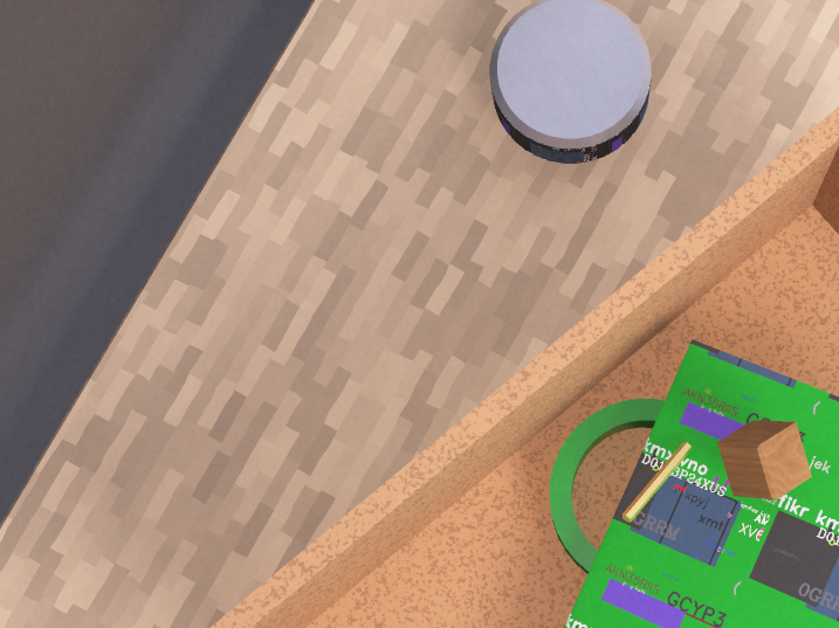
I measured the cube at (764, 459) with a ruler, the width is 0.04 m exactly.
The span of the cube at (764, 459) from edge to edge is 0.04 m.
